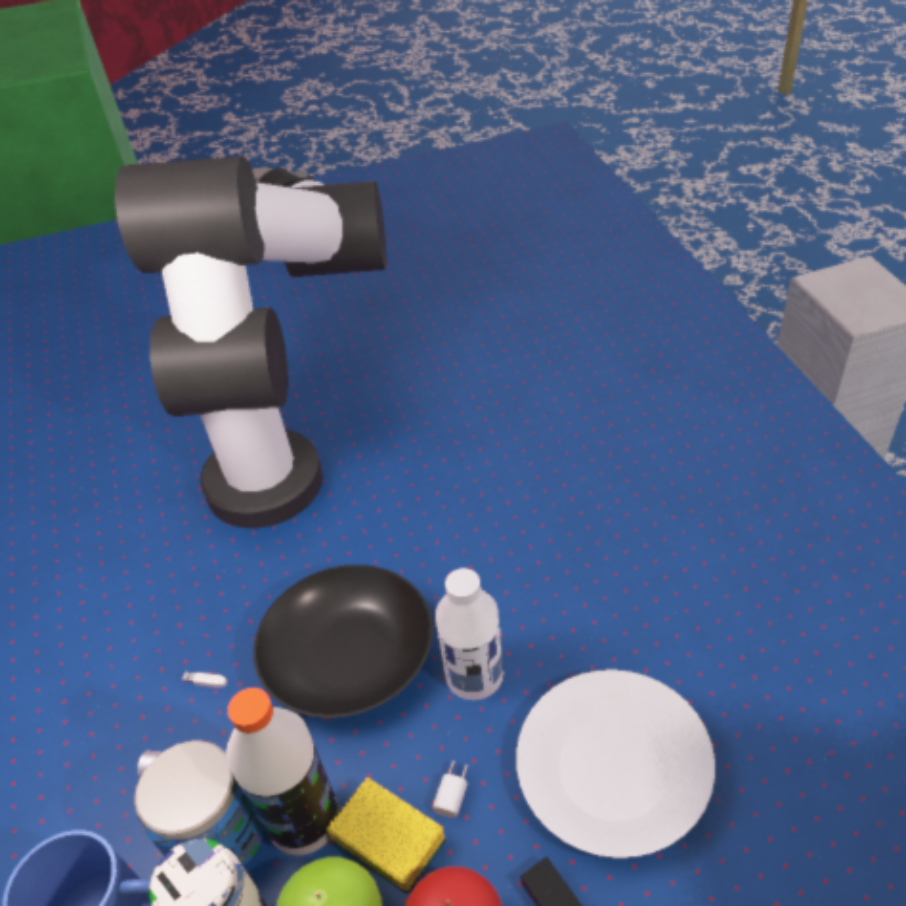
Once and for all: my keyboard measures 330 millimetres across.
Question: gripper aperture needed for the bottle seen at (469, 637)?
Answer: Close to 52 millimetres.

